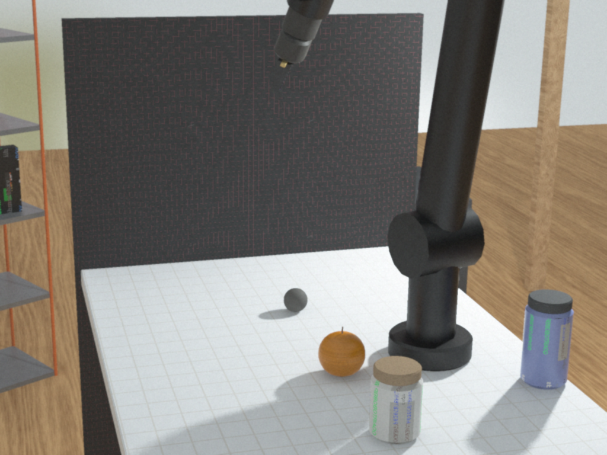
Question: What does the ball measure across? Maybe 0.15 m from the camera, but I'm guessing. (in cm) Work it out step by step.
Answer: Distance from the camera ≈ 172.8 cm
Edges: (283, 300), (307, 300)
Span in the image = 307 - 283 = 24 px
Focal length ≈ 1060 px
Physical span = distance from the camera · span in the image / focal length = 172.8 · 24 / 1060 = 3.9 cm
